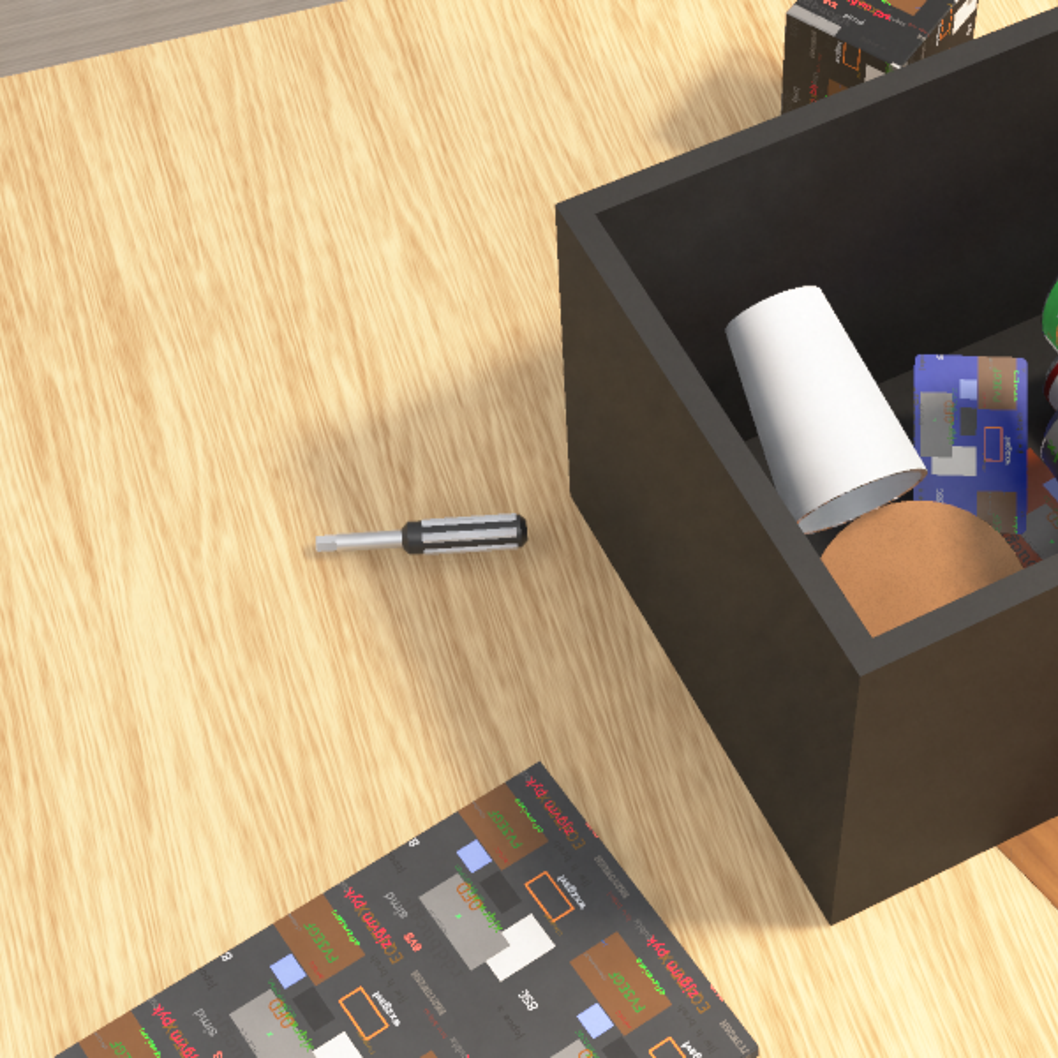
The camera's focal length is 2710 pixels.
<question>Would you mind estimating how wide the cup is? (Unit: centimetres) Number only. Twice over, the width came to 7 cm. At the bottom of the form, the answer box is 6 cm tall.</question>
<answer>7</answer>
